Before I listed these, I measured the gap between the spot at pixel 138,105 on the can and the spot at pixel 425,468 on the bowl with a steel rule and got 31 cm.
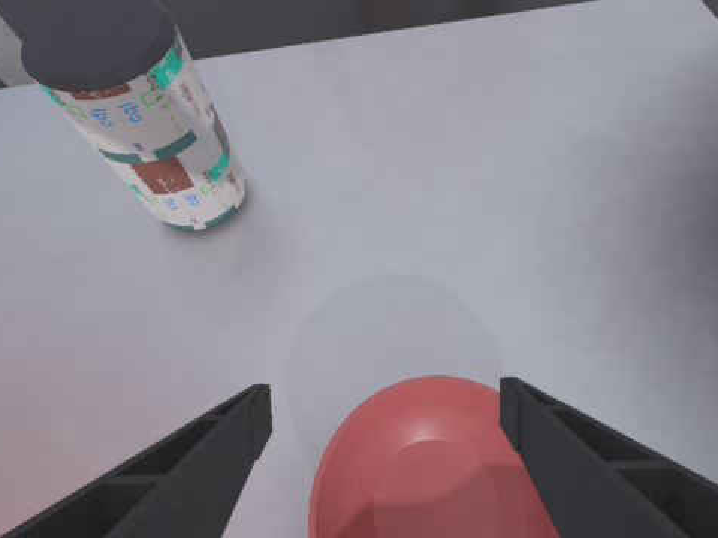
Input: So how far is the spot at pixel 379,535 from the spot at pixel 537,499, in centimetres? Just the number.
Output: 10.9
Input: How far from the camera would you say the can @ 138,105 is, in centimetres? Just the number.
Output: 27.5
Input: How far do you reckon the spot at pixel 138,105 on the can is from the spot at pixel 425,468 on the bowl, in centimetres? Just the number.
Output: 31
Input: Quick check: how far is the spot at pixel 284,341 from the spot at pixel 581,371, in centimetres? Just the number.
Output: 24.2
